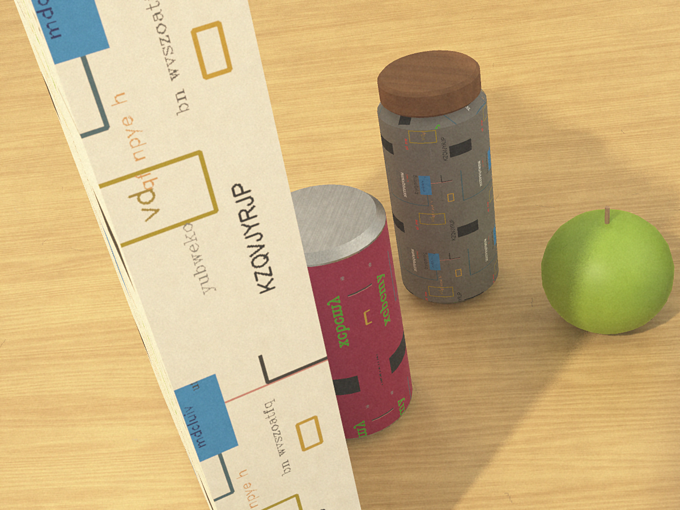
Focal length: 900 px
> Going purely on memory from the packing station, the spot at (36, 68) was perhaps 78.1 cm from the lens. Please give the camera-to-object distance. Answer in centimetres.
Approximately 99.2 cm
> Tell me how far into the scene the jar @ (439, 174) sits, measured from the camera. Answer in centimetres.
Approximately 49.2 cm
